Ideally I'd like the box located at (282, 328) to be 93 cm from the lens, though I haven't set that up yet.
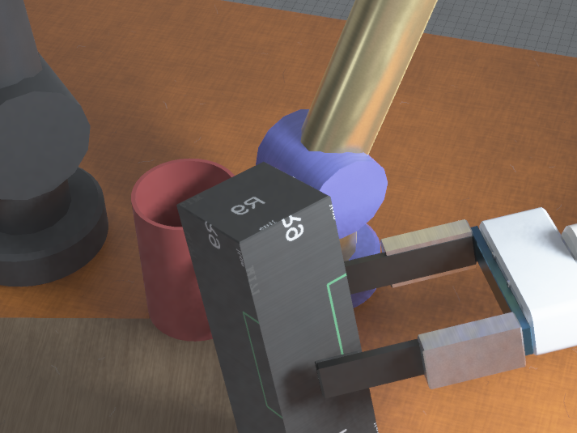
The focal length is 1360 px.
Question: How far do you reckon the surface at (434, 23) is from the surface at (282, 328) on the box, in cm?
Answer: about 179.8 cm

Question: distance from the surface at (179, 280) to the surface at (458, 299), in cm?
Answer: about 22 cm

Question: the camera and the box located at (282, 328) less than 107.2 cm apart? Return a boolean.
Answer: true

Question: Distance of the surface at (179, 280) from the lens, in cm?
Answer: about 97.4 cm

